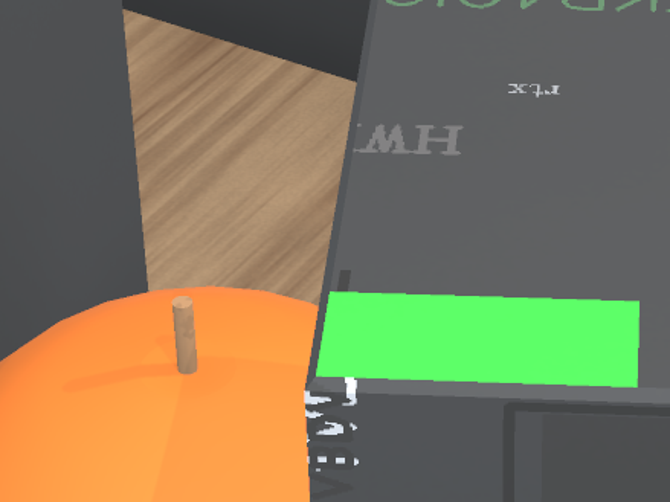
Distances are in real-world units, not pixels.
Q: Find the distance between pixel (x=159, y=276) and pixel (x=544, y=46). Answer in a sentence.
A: The straight-line distance between pixel (x=159, y=276) and pixel (x=544, y=46) is 257 millimetres.
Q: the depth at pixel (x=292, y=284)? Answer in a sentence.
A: The range from the camera to pixel (x=292, y=284) is 497 millimetres.
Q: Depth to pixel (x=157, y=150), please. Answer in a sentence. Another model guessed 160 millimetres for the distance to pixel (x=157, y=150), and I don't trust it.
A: Pixel (x=157, y=150) sits 532 millimetres from the camera.
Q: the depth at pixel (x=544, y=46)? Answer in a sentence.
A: Along the camera's viewing axis, pixel (x=544, y=46) is 249 millimetres out.
